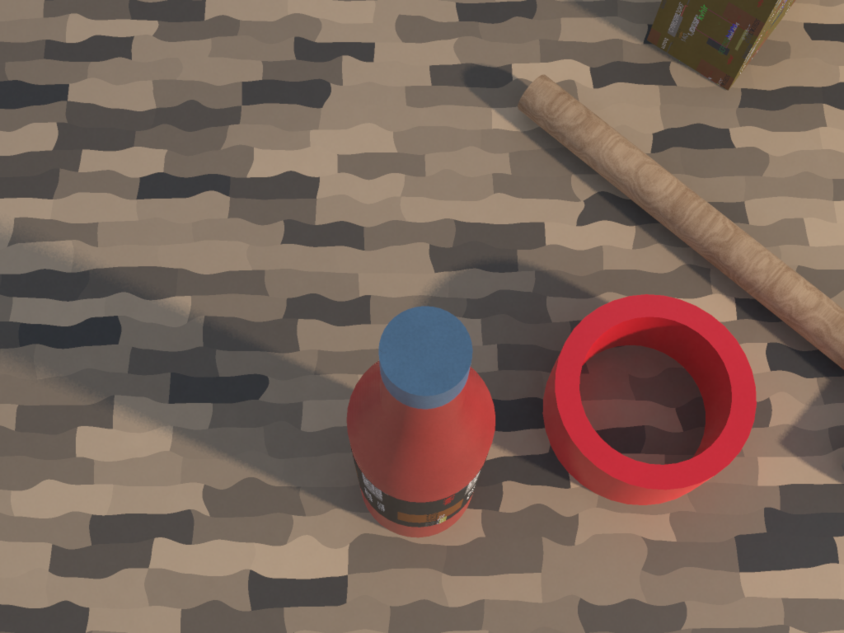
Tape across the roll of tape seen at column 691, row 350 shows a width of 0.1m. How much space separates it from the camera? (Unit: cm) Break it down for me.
Real size ≈ 10.0 cm (given)
Edge pixels: (561, 463), (731, 334)
Size in the image = sqrt((731 - 561)^2 + (463 - 334)^2) = 213 px
Focal length ≈ 1050 px
Depth = focal length * real size / size in the image = 1050 * 10.0 / 213 = 49.3 cm
